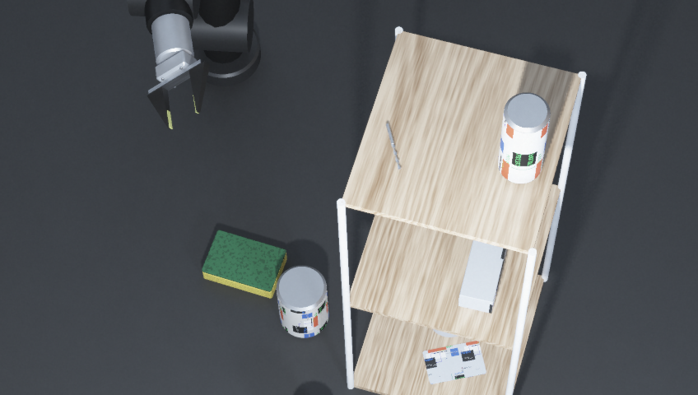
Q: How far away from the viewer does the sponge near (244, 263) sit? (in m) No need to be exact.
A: About 2.8 meters.
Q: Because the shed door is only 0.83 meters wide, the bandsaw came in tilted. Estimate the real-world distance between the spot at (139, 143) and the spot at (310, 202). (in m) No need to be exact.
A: About 0.3 meters.
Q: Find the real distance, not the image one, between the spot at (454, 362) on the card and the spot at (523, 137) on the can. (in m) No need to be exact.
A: About 0.7 meters.
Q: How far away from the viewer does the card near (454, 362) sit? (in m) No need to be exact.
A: About 2.7 meters.
